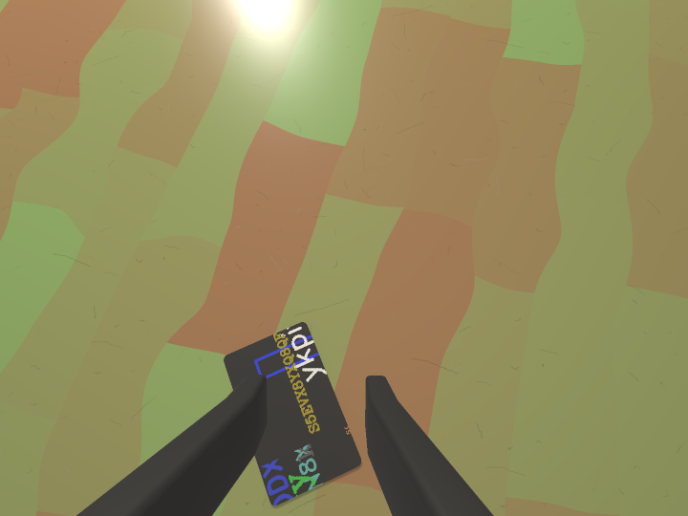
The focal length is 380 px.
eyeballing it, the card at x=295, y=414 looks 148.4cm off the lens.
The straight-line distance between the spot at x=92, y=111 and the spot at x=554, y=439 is 37.7cm.
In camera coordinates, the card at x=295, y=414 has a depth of 21.6cm.
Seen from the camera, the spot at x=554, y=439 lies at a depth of 20.8cm.
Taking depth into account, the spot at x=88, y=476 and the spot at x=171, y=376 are 6.7cm apart.
